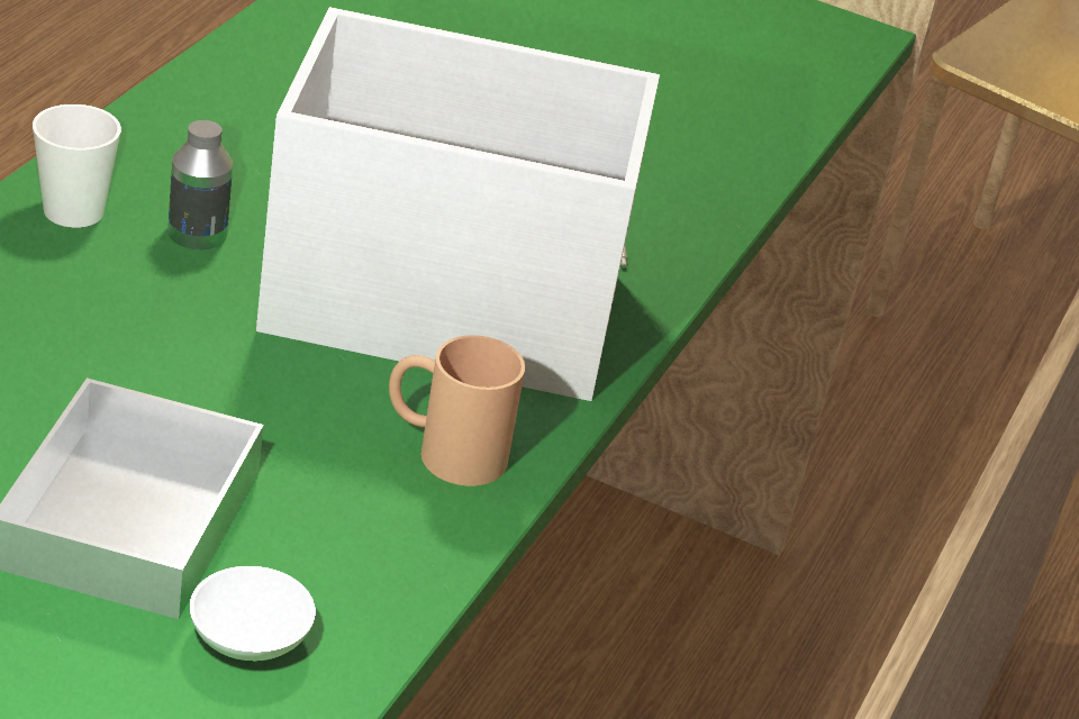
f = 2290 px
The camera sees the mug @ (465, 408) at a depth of 1.83 m.
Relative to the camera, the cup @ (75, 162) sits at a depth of 2.04 m.
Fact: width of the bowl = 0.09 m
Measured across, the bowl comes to 0.09 m.
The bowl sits 1.72 m from the camera.
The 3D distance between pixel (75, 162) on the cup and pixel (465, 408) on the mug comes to 0.46 m.
